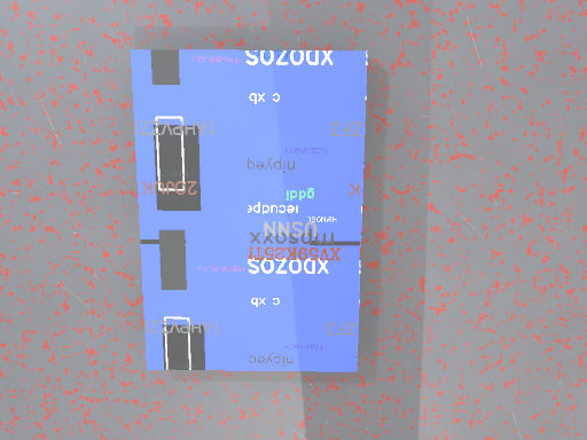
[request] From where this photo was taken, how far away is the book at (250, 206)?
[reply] roughly 346 millimetres
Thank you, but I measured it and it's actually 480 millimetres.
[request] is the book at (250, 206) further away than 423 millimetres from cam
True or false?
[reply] true
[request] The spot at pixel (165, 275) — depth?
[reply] roughly 494 millimetres
